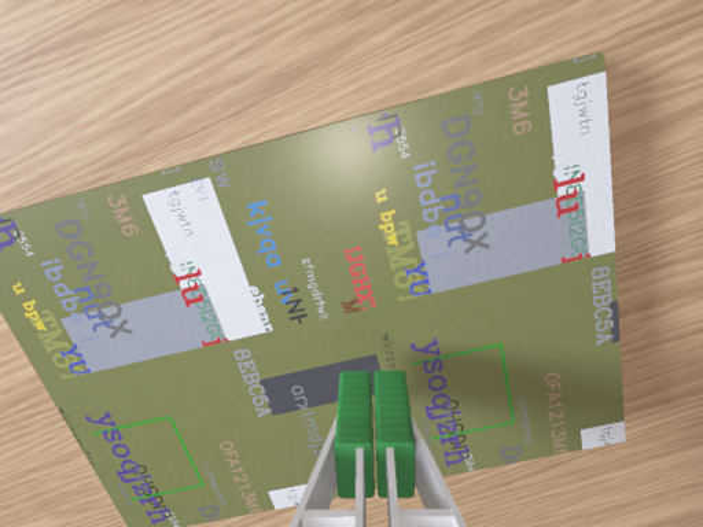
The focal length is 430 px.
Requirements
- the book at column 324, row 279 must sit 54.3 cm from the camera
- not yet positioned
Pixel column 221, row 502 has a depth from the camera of 17.5 cm.
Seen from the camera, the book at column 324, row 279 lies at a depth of 14.2 cm.
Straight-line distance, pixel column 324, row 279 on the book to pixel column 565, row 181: 8 cm.
